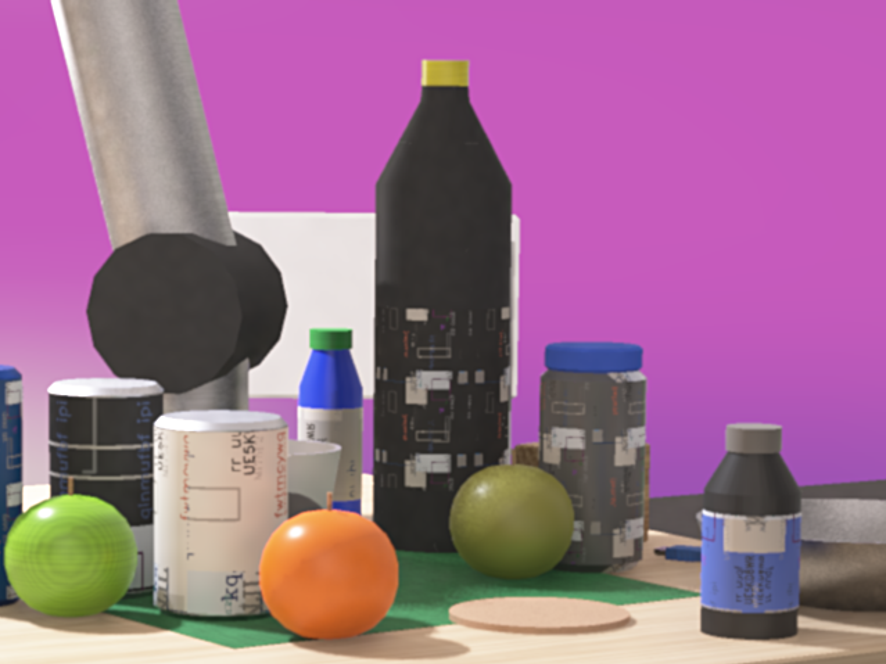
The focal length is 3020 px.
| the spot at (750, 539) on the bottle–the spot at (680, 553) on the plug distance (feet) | 0.9 |
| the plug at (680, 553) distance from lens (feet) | 6.2 |
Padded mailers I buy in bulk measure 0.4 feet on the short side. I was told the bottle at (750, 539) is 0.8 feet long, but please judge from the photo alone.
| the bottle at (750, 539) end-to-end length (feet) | 0.4 |
